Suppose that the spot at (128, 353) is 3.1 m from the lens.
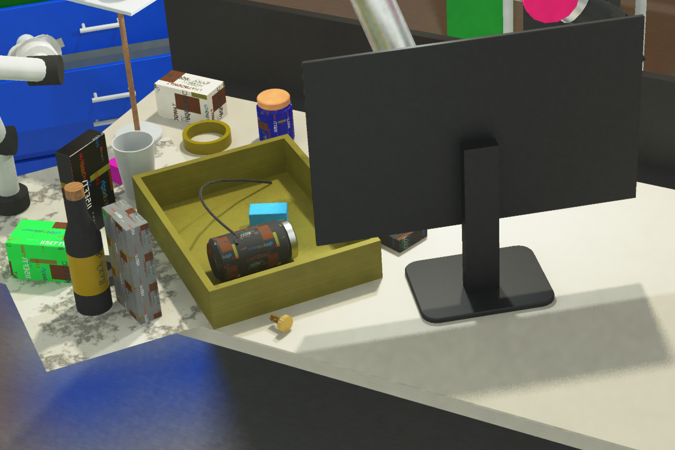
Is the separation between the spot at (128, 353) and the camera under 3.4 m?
yes
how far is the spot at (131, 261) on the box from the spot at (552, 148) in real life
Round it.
0.6 m
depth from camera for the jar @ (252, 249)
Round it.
2.3 m
